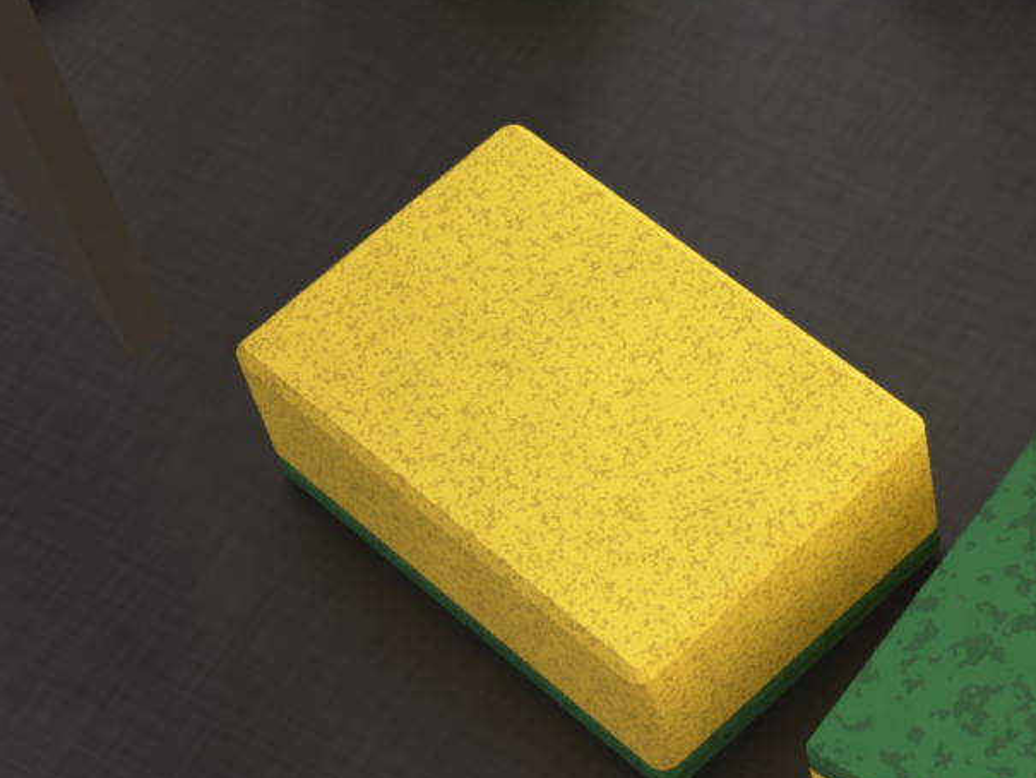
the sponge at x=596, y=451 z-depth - 61 cm.
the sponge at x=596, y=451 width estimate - 8 cm.
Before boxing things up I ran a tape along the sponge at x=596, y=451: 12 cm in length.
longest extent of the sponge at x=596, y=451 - 12 cm.
